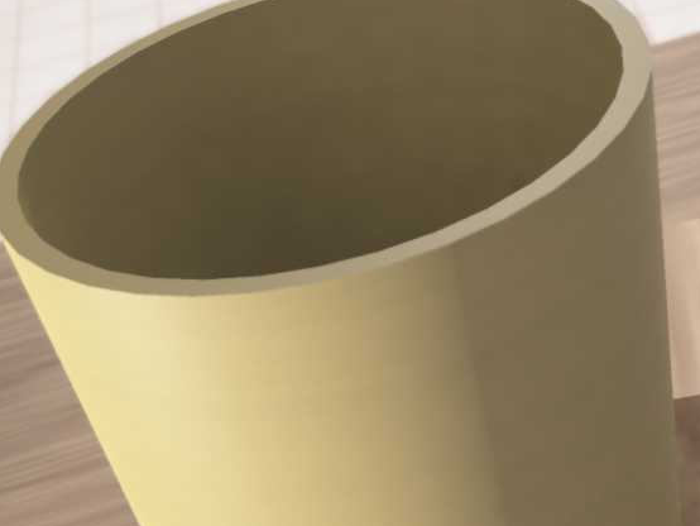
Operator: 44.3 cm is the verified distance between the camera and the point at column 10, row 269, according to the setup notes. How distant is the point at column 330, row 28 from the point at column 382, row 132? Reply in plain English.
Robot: 1.4 cm
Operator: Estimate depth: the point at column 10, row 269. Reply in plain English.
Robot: Depth: 44.3 cm.
